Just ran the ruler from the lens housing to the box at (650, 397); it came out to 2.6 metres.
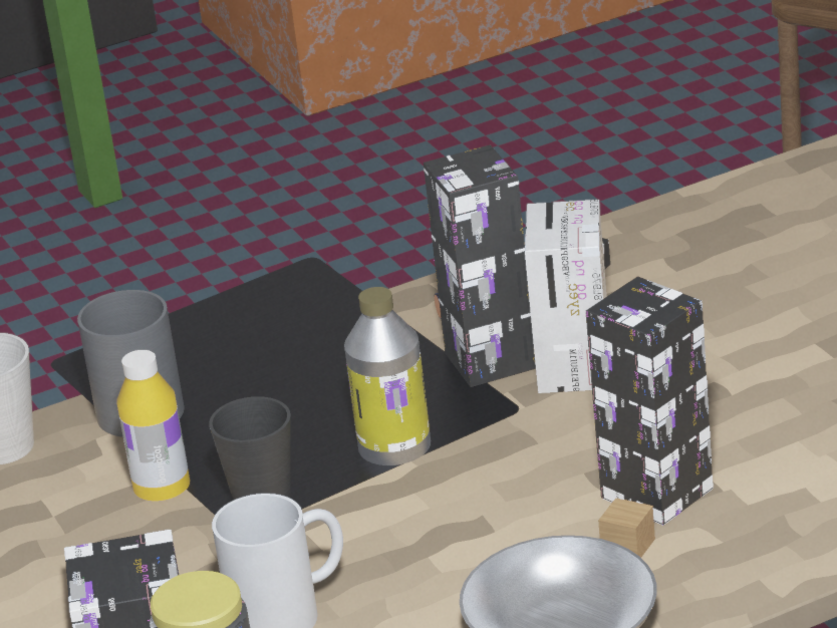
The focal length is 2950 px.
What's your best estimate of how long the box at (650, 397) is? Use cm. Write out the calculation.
Distance: about 260.0 cm, as given
Edge pixels: (641, 278), (658, 522)
Apparent size = sqrt((658 - 641)^2 + (522 - 278)^2) = 245 px
Real size = distance * apparent size / focal length = 260.0 * 245 / 2950 = 21.6 cm
